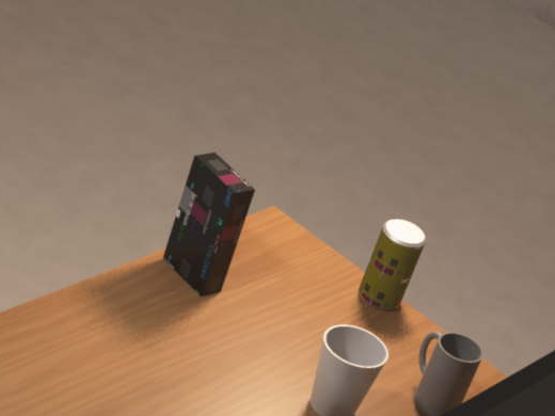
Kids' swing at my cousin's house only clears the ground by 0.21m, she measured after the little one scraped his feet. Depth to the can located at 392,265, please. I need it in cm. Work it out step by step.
Actual size ≈ 6.4 cm
Edges: (371, 256), (412, 273)
Size in pixels = √((412 - 371)² + (273 - 256)²) = 44 px
Focal length ≈ 1930 px
Depth = focal length · actual size / size in pixels = 1930 · 6.4 / 44 = 280.7 cm
